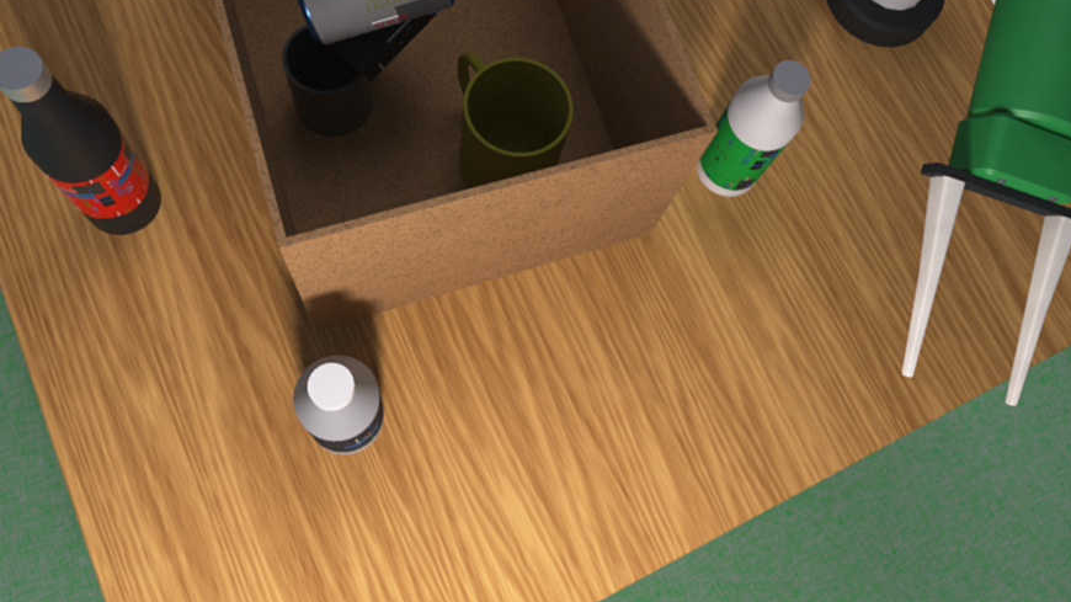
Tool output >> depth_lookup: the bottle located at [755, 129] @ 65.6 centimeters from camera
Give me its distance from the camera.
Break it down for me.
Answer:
Depth ≈ 65.6 cm (your figure)
Answer: 65.6 cm
